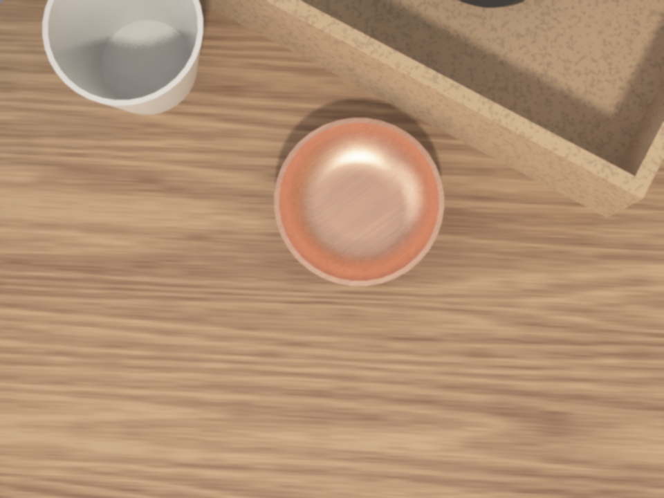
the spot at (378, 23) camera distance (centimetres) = 65
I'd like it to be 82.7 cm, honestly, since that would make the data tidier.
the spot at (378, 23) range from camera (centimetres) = 65
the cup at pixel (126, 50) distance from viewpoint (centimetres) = 64.8
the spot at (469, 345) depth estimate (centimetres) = 63.2
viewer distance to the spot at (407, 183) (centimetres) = 63.6
